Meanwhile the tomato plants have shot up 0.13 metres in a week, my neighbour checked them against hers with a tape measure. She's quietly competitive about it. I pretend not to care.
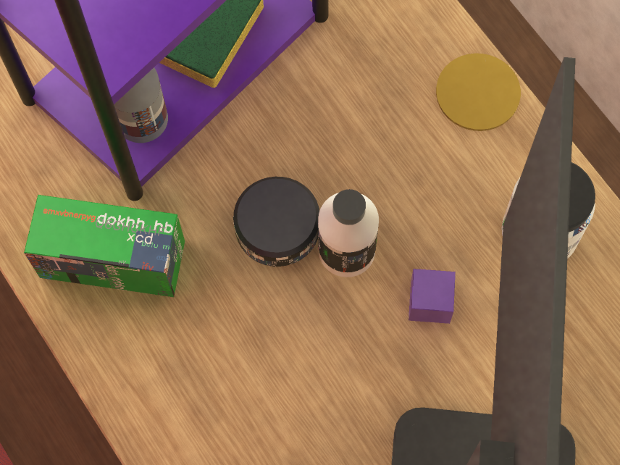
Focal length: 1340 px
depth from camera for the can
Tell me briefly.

Looks like 1.3 metres.

